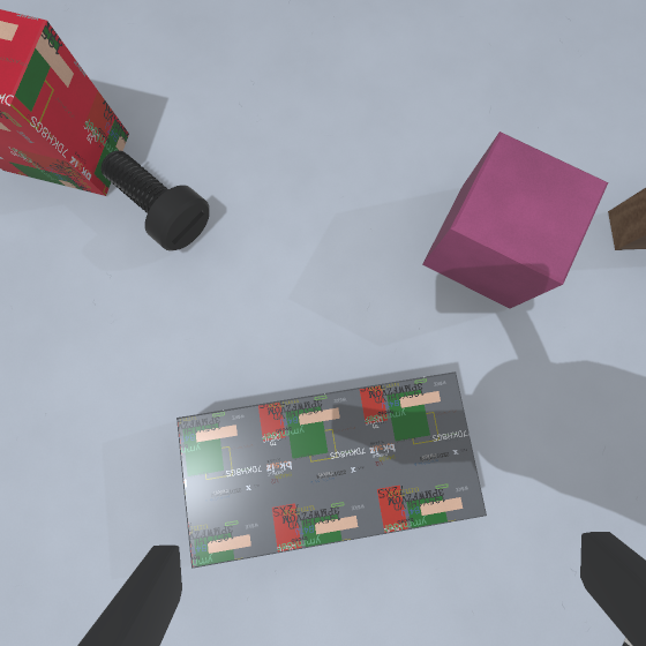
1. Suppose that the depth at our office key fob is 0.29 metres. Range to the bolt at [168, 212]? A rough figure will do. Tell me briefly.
About 0.23 metres.
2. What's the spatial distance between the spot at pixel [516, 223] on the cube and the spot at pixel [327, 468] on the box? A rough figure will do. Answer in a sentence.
That's roughly 0.15 metres.
